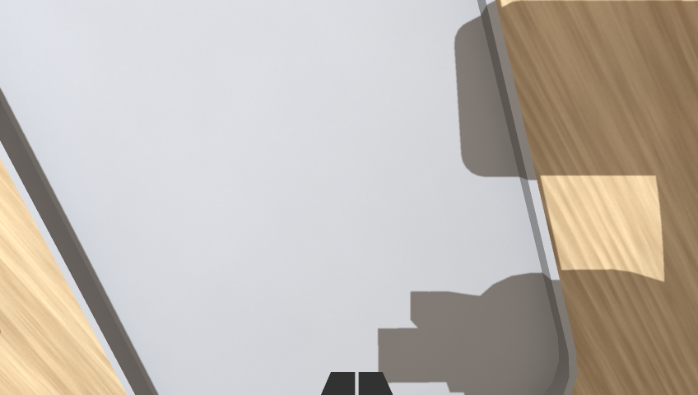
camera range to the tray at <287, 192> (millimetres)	150
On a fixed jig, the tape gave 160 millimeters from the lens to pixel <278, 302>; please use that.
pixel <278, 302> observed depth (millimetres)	160
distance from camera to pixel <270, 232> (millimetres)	153
